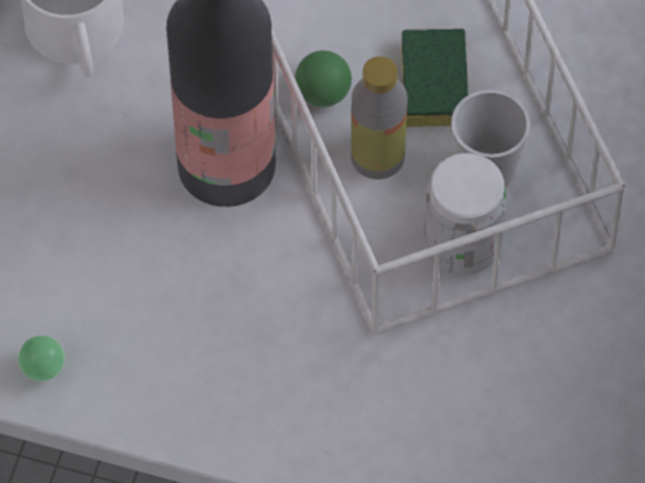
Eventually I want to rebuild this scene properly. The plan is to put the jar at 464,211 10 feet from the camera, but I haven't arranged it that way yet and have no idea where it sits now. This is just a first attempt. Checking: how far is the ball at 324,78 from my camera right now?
It's about 9.7 feet away.
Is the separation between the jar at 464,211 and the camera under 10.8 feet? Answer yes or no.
yes
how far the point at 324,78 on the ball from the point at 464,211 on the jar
roughly 0.7 feet
